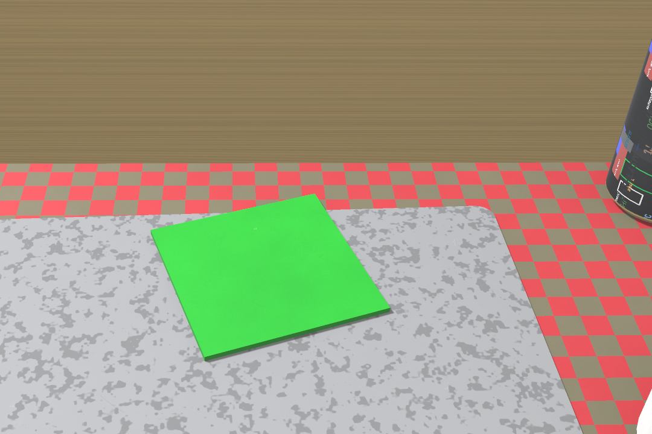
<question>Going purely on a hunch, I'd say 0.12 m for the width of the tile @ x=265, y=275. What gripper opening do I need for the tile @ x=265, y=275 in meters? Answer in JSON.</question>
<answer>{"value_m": 0.089}</answer>
